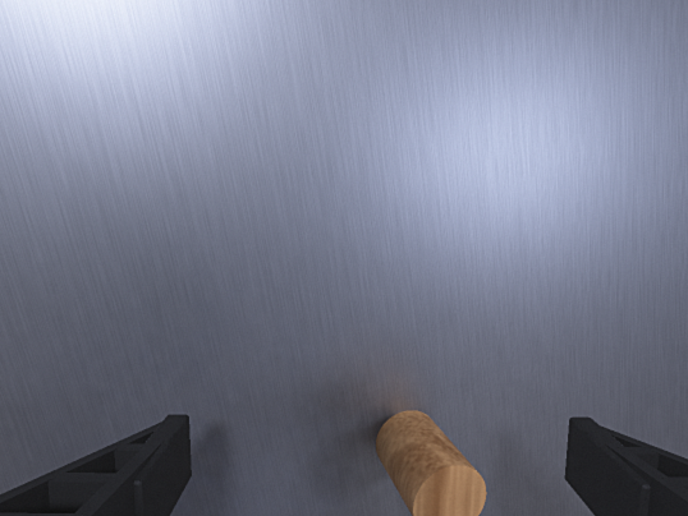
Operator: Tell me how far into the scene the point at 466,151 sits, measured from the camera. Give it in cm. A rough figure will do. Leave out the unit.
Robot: 17
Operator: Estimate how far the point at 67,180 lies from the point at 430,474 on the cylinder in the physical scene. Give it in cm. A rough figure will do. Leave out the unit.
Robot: 14
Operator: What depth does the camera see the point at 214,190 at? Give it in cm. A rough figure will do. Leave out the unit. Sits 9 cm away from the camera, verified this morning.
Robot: 9
